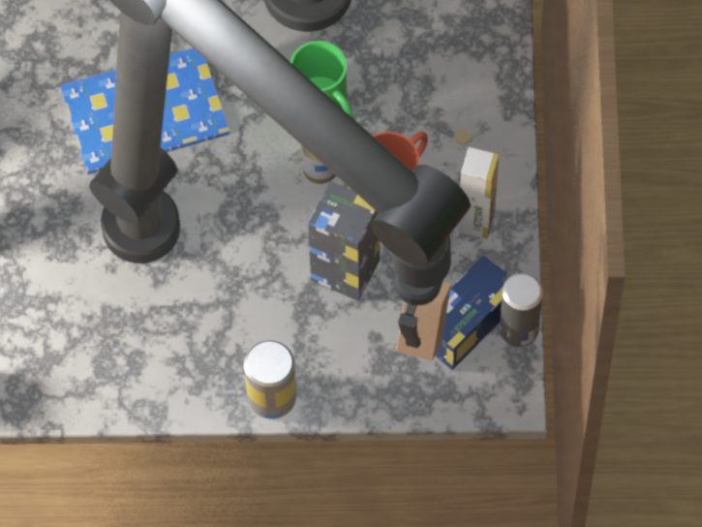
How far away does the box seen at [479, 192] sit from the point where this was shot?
~447 centimetres.

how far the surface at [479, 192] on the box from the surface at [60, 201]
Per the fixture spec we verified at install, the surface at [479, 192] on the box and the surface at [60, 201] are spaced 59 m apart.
59 m can't be right. It looks like about 59 centimetres.

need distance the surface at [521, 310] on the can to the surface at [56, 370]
~64 centimetres.

